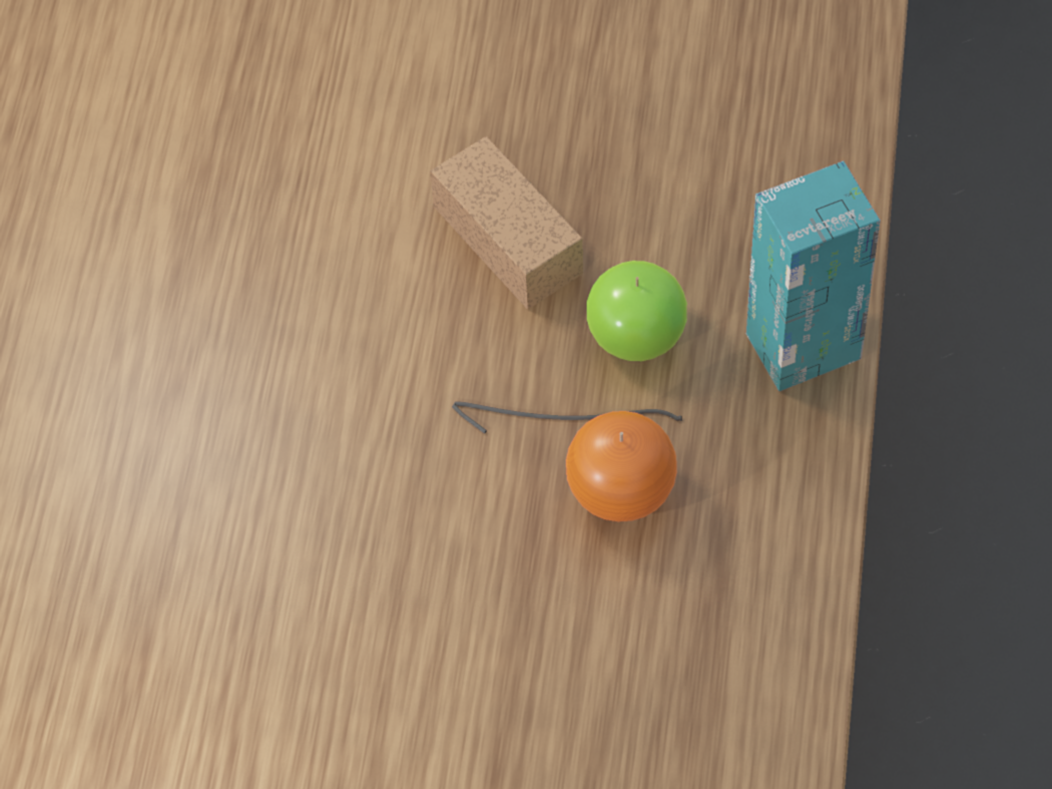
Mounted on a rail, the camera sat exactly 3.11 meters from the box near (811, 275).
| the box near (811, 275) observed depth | 3.11 meters |
